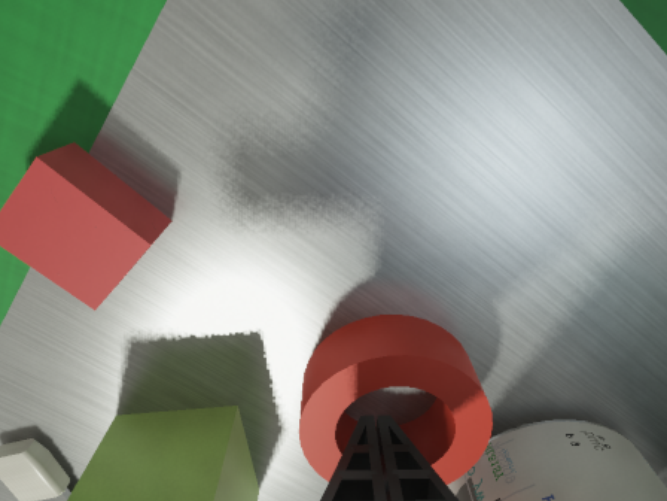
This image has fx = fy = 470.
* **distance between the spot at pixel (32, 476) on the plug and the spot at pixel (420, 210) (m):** 0.144
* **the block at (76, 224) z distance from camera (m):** 0.1
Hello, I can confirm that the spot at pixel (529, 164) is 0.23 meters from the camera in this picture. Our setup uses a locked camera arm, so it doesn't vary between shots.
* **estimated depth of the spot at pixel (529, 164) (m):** 0.23
